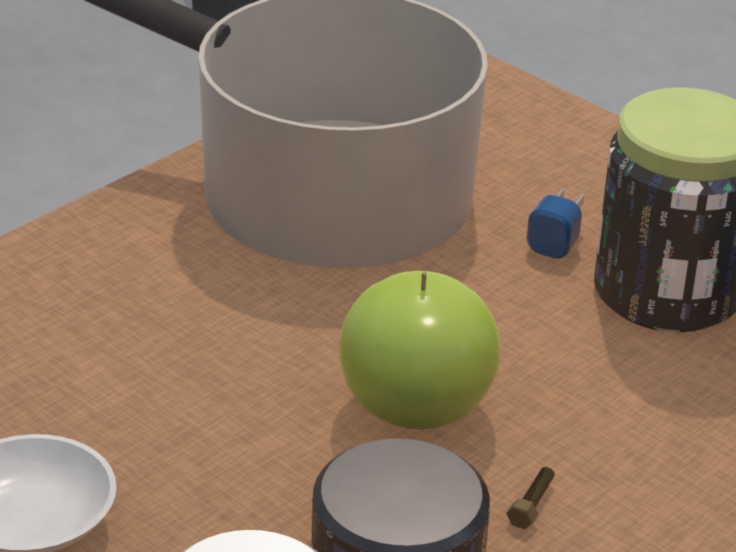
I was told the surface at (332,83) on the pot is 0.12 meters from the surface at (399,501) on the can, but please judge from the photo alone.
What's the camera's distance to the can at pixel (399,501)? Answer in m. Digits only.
0.957
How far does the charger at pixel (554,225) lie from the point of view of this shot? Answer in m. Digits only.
1.175
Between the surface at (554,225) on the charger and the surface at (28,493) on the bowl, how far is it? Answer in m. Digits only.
0.356
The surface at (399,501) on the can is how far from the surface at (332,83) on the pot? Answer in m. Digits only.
0.406
